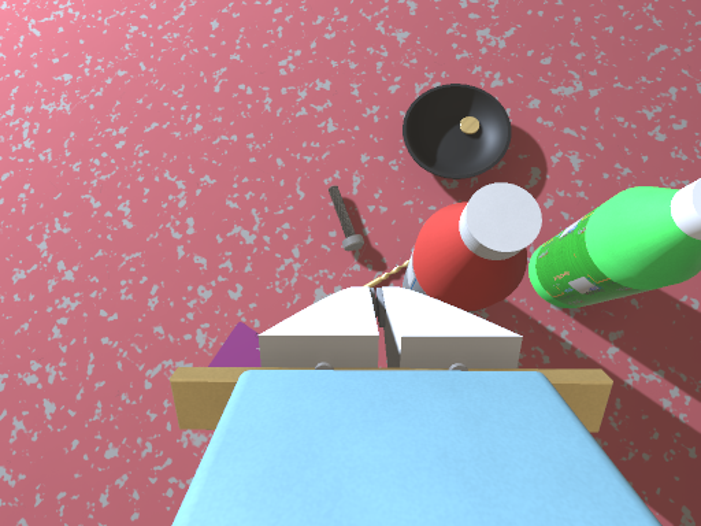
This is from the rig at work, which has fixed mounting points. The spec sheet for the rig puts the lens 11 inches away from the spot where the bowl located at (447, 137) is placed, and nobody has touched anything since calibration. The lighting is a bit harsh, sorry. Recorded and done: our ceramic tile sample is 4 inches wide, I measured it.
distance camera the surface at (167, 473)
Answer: That's 9 inches.
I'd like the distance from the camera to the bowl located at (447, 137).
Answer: That's given as 11 inches.
